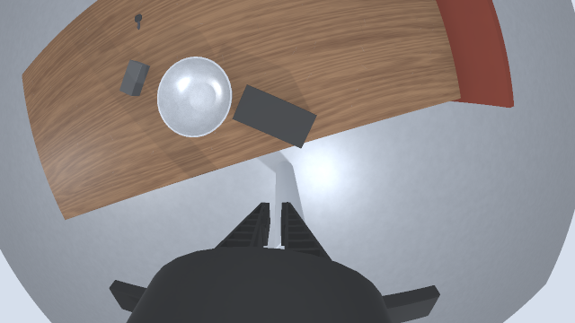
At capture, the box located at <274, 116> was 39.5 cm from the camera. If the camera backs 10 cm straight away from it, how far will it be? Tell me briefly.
That would be 49.5 cm.
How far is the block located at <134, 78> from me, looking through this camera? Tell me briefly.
The depth of the block located at <134, 78> is 39 cm.
